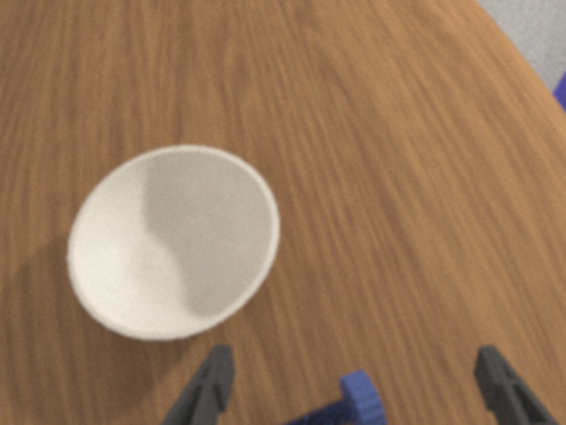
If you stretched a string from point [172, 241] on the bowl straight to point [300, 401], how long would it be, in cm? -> 10.4 cm
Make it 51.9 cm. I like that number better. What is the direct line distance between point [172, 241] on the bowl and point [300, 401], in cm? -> 10.4 cm
